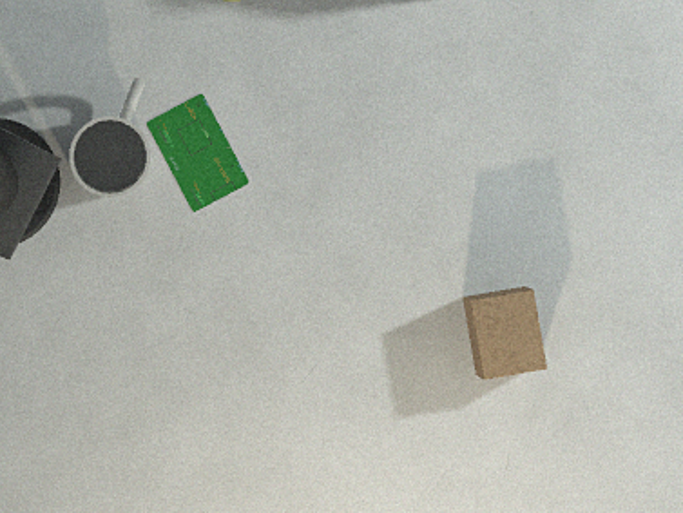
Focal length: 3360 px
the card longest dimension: 0.08 metres
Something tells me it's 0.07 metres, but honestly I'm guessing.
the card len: 0.08 metres
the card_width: 0.05 metres
